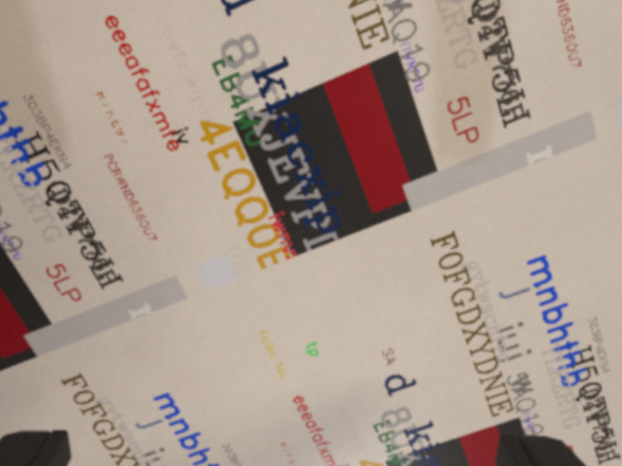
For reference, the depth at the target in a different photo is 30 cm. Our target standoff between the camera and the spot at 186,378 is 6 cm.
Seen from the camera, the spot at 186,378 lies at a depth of 11 cm.
